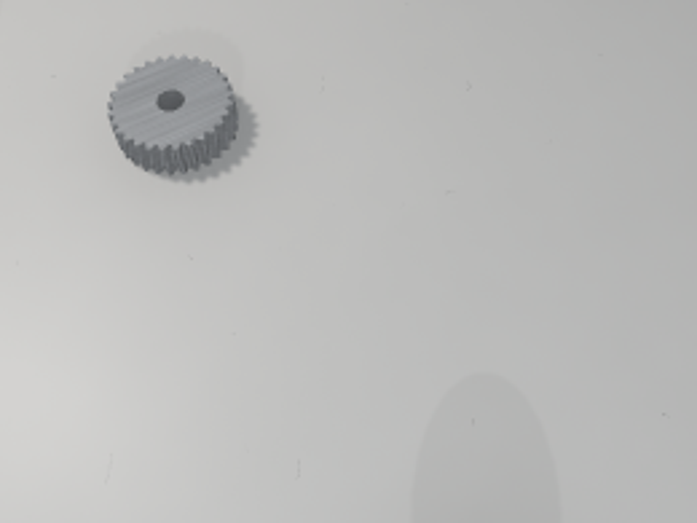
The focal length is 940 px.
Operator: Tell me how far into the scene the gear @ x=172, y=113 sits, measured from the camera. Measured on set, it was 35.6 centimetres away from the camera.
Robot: 35.6 centimetres.
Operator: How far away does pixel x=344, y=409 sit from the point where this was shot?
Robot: Around 30.7 centimetres.
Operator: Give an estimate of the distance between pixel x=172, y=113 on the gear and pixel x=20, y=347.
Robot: Around 10.1 centimetres.
